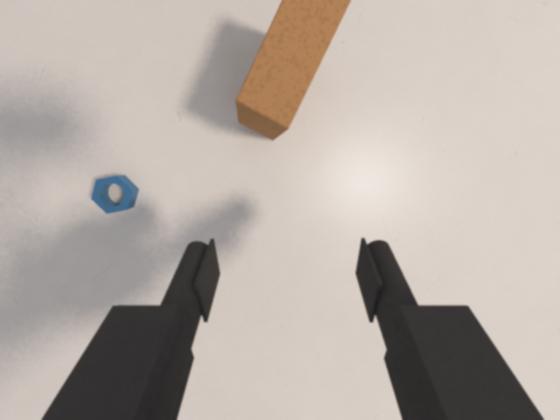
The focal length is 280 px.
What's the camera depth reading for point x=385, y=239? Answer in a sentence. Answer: The range from the camera to point x=385, y=239 is 25.3 centimetres.
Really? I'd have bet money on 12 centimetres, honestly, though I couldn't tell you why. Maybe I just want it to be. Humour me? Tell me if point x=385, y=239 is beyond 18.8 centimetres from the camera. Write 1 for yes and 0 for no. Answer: 1
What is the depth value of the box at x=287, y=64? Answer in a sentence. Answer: The box at x=287, y=64 is at a depth of 14 centimetres.
